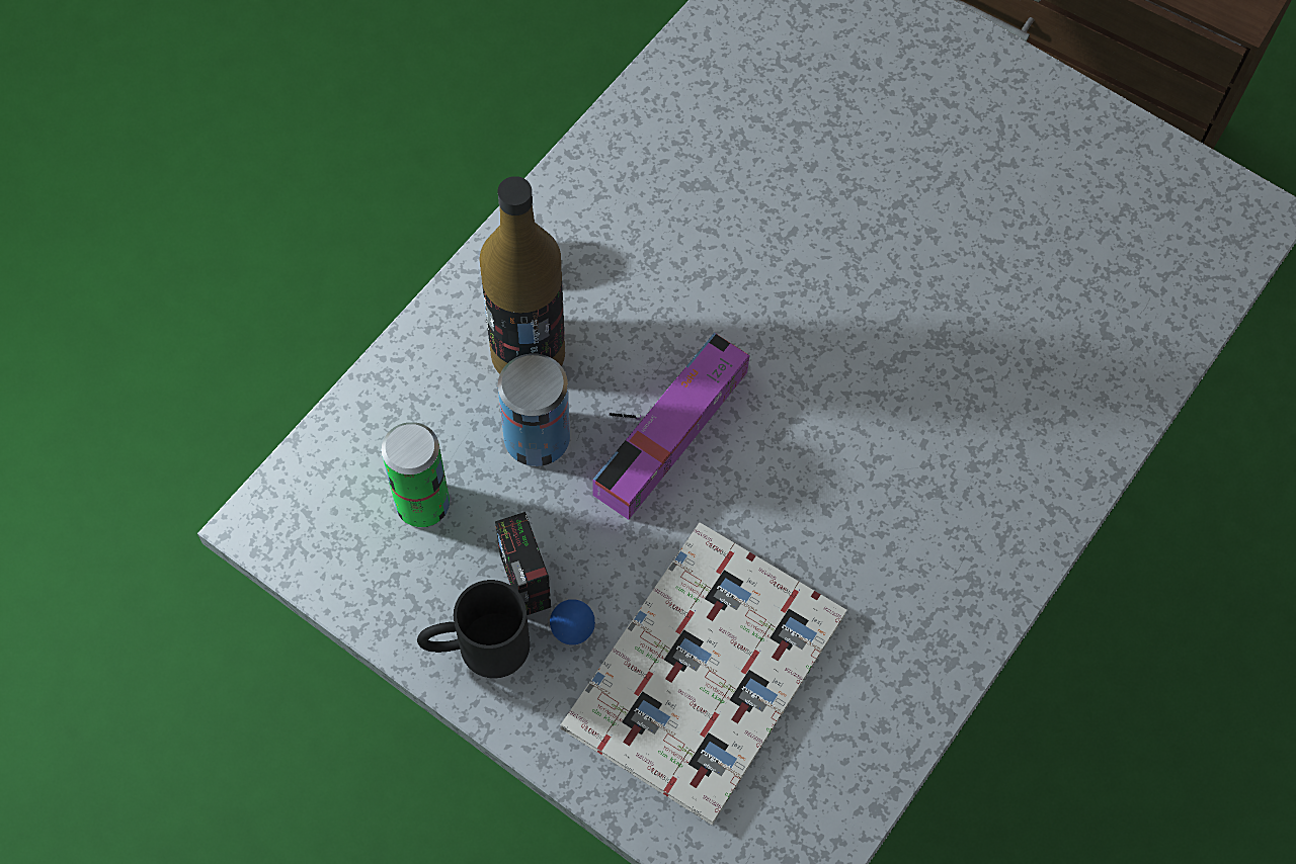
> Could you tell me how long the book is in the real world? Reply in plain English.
Somewhere around 24 cm.
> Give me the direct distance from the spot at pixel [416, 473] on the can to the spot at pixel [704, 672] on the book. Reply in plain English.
approx 33 cm
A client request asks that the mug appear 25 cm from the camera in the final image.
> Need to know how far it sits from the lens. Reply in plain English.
Roughly 178 cm.
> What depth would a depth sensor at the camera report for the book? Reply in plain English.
The camera is 175 cm from the book.
